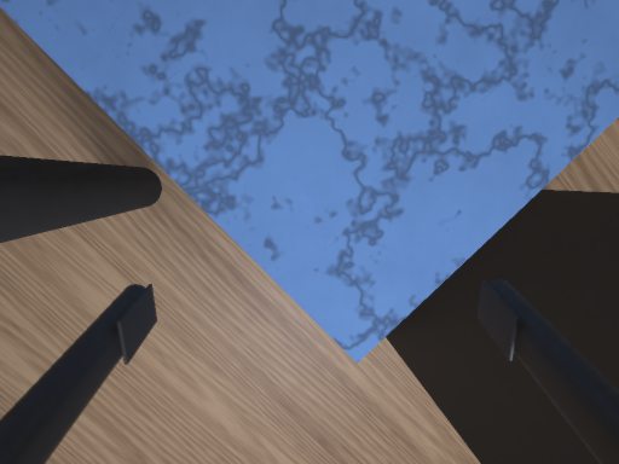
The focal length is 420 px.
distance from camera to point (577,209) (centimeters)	85.7
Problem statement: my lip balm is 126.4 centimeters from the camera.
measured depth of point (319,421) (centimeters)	105.8
